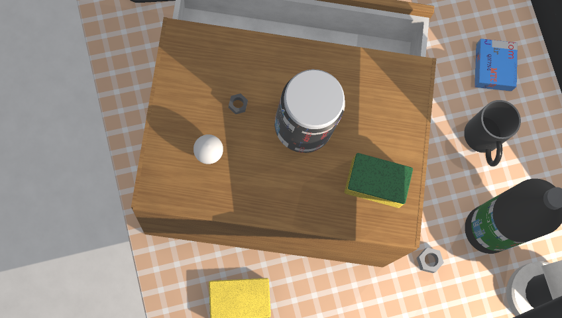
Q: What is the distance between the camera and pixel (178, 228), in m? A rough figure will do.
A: 1.4 m
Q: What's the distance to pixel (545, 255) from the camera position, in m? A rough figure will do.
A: 1.5 m
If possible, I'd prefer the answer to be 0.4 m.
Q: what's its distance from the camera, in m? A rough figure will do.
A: 1.5 m
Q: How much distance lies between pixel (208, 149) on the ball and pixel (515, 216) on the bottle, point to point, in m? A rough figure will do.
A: 0.5 m
